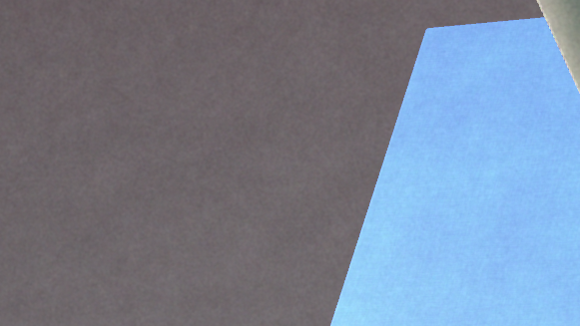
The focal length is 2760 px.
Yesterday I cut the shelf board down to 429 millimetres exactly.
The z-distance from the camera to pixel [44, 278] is 2787 millimetres.
